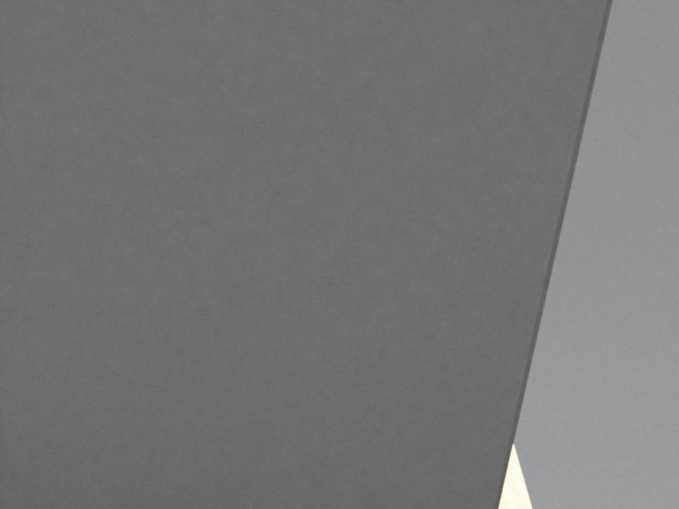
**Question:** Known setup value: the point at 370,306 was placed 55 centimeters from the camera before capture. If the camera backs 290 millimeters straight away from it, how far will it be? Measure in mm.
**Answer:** 840 millimeters

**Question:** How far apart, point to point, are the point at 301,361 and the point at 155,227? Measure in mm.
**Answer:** 72 millimeters

